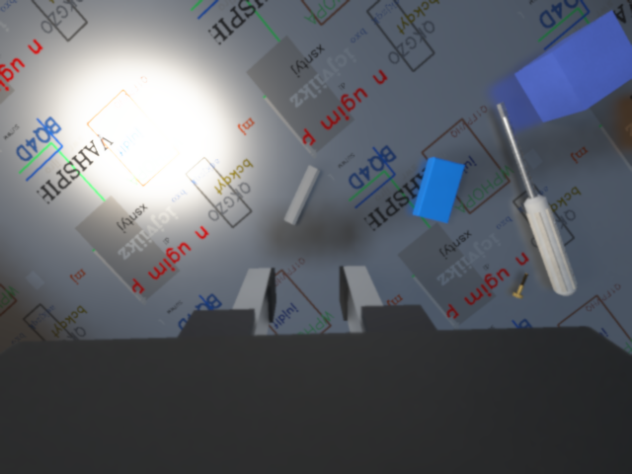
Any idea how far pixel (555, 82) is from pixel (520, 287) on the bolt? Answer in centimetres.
14.4 centimetres
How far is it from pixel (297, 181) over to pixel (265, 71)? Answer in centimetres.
8.1 centimetres
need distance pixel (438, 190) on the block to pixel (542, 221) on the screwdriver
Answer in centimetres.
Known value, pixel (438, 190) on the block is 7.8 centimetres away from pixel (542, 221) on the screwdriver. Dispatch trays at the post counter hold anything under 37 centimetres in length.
7.8 centimetres
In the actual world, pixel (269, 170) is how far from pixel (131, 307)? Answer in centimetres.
15.1 centimetres
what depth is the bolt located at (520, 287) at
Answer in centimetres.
26.9 centimetres
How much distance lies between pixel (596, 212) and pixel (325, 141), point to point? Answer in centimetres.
21 centimetres
